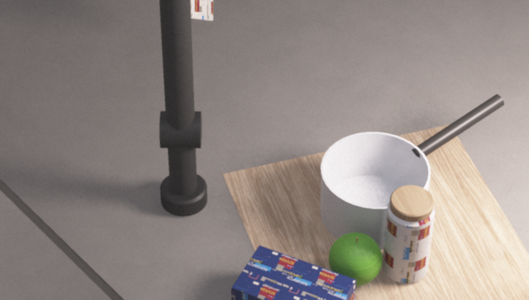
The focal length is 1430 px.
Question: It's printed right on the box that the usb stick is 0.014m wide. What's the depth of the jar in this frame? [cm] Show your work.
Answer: Actual size ≈ 6.9 cm
Edges: (385, 231), (431, 237)
Size in the image = √((431 - 385)² + (237 - 231)²) = 46 px
Distance = focal length × actual size / size in the image = 1430 × 6.9 / 46 = 214.5 cm
